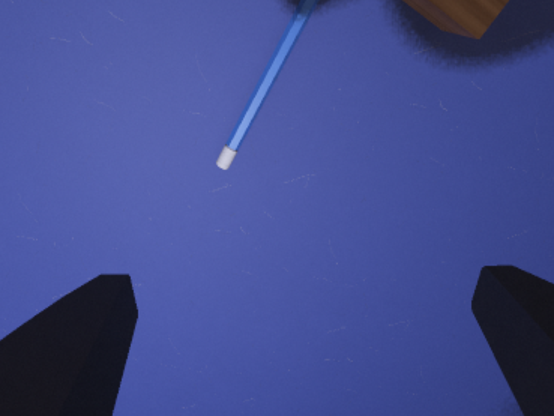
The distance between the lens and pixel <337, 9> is 10.3 inches.
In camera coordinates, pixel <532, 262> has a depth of 13.5 inches.
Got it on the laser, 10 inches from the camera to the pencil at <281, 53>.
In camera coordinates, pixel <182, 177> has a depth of 11.5 inches.
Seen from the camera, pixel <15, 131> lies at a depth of 10.8 inches.
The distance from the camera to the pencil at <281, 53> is 10 inches.
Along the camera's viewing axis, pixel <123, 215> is 11.9 inches out.
